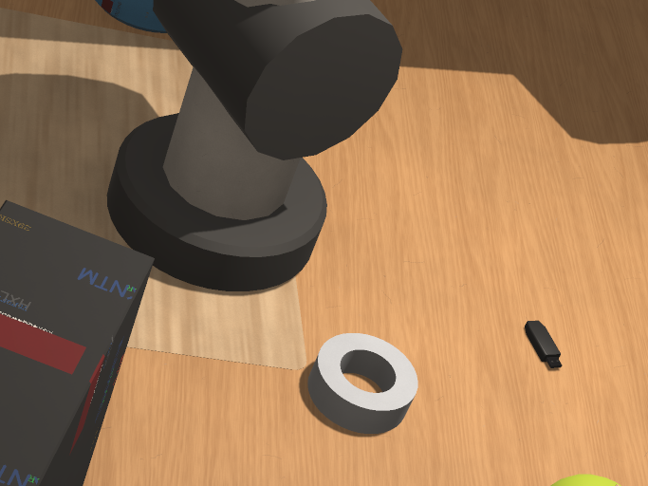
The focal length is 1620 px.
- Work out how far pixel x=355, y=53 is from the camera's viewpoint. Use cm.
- 84.1 centimeters
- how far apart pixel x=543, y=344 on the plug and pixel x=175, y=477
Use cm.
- 26.2 centimeters
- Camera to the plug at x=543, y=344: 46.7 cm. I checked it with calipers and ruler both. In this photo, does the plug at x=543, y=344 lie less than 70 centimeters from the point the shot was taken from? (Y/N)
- Y
